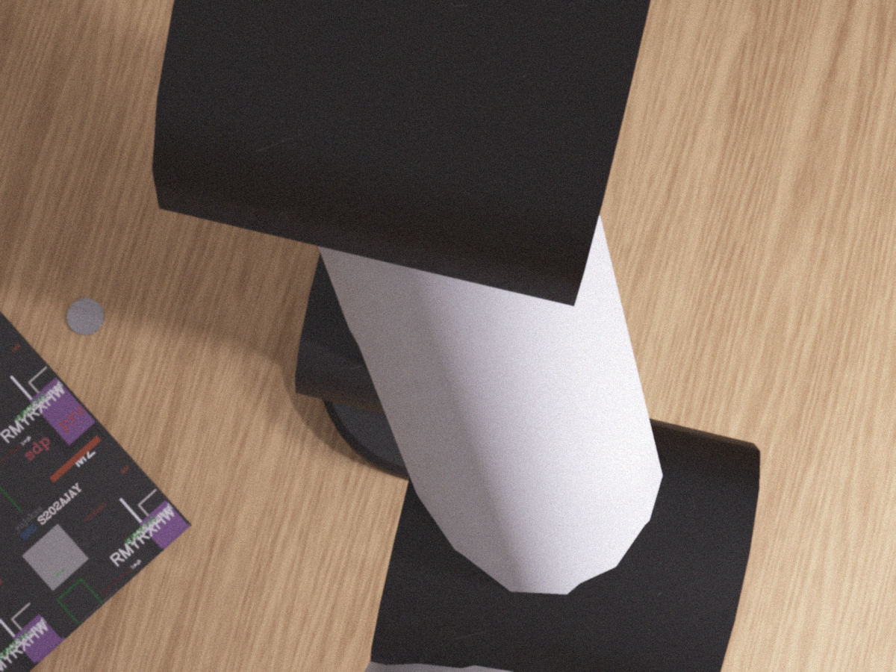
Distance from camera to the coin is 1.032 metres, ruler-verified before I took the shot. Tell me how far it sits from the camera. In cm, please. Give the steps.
Depth = 103.2 cm, as given
There's nothing to calculate: the depth is 103.2 cm.
